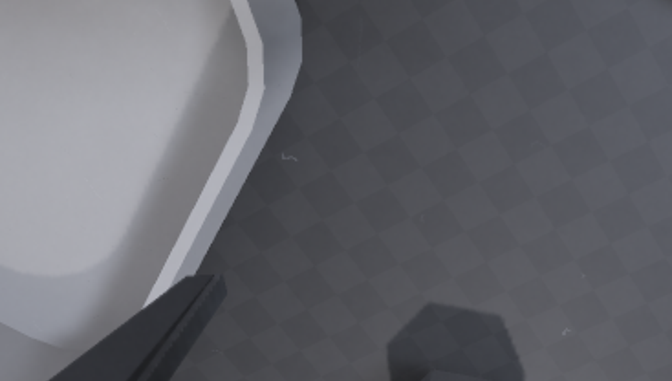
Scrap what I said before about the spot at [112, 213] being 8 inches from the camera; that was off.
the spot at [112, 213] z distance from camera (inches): 9
